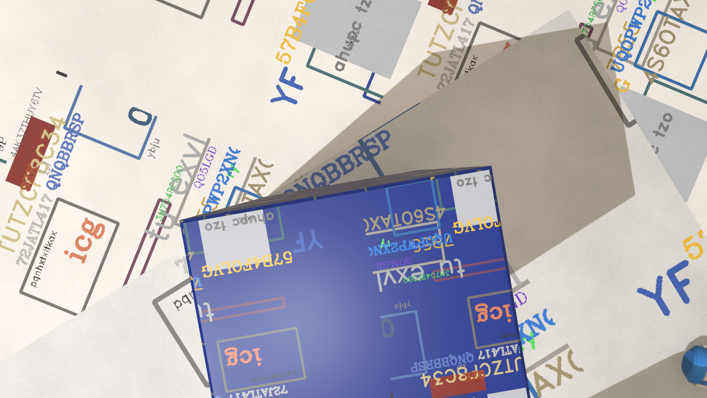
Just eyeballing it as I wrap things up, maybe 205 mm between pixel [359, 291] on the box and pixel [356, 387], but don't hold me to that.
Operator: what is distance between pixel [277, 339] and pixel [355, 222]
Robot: 32 mm
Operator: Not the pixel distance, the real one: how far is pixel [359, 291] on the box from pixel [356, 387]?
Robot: 22 mm
